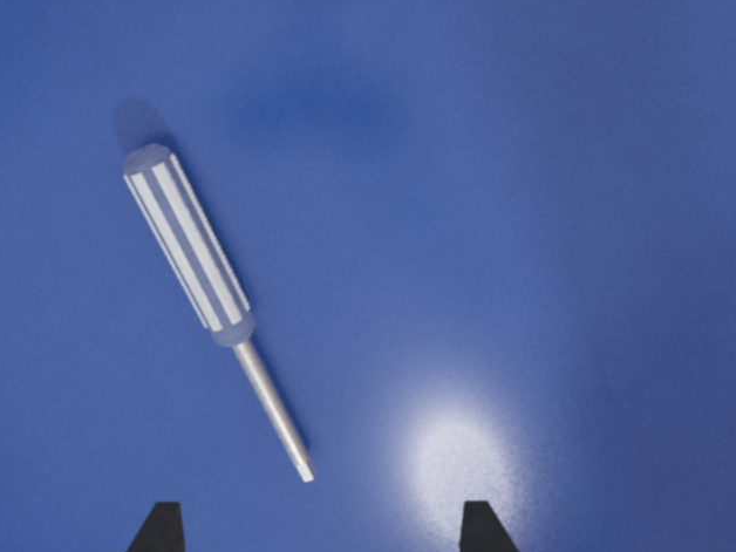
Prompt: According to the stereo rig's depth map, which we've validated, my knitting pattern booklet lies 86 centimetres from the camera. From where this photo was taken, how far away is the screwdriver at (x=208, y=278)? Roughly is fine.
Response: 22 centimetres

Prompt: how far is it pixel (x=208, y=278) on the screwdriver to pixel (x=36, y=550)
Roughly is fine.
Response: 17 centimetres

